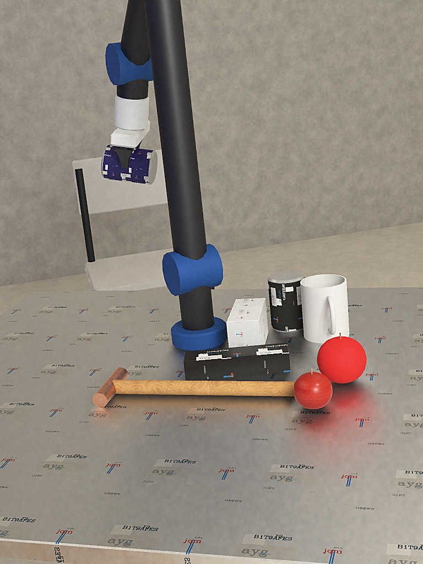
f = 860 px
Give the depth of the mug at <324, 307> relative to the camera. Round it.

around 1.6 m

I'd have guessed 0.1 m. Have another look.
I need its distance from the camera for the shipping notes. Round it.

around 1.6 m

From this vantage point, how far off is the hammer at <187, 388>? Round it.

around 1.5 m

